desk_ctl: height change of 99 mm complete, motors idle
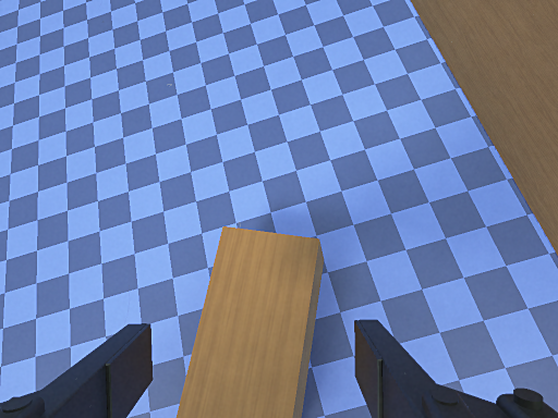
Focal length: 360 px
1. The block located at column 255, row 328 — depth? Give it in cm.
19.9
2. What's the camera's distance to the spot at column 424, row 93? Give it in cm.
29.7
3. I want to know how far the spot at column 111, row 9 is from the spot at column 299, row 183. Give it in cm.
30.7
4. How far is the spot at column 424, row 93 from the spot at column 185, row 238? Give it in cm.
22.8
